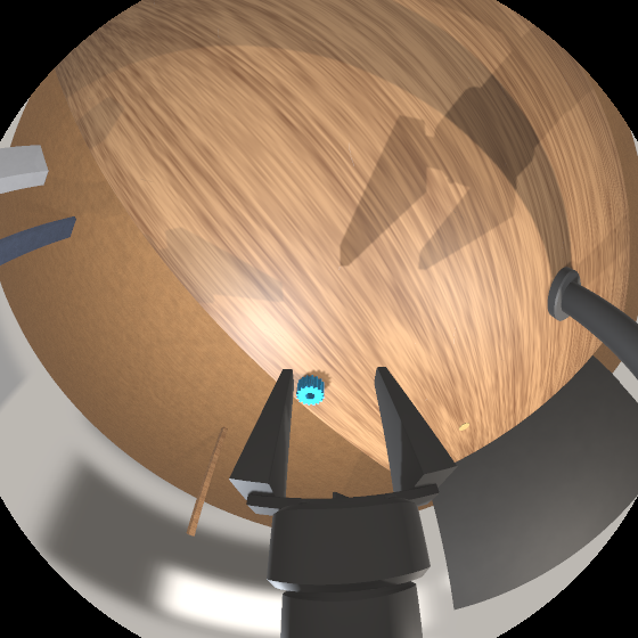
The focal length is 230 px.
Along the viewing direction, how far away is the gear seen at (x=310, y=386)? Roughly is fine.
The gear seen at (x=310, y=386) sits 27 centimetres from the camera.
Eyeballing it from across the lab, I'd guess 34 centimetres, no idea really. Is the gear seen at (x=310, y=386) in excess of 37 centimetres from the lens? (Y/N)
N
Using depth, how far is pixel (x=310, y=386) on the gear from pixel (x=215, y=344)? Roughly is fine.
A string stretched from pixel (x=310, y=386) on the gear to pixel (x=215, y=344) would measure 113 centimetres.
